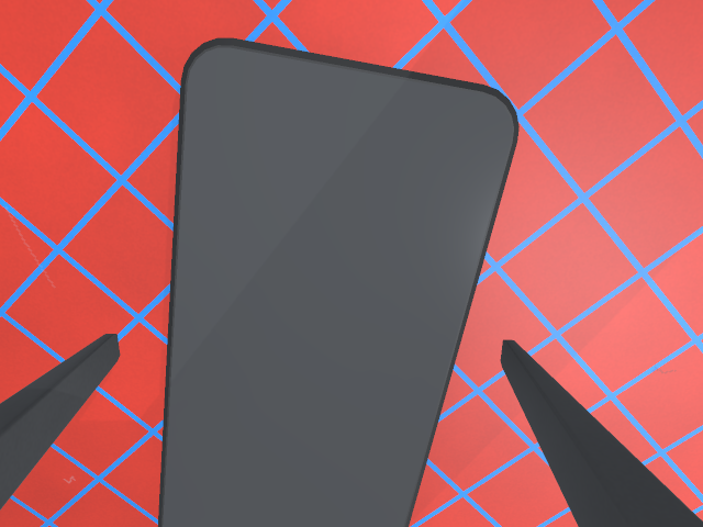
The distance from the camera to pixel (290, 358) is 13.2 cm.
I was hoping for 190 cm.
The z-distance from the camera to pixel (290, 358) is 13.2 cm.
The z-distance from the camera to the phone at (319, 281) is 12.4 cm.
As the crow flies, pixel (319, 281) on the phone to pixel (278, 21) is 5.9 cm.
